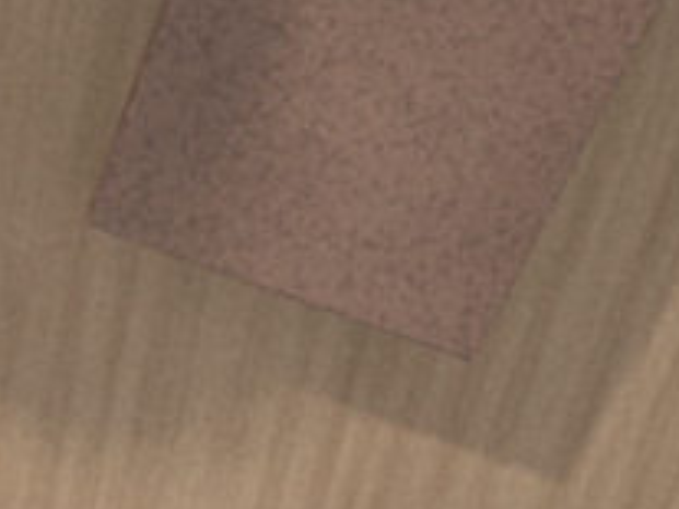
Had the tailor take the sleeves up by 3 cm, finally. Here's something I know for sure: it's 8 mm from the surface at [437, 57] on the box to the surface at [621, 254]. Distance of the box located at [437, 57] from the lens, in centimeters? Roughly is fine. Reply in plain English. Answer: About 20 cm from the camera.
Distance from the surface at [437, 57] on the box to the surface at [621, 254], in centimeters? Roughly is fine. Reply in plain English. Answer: Roughly 8 cm. The 8 mm figure must have the wrong number or unit.
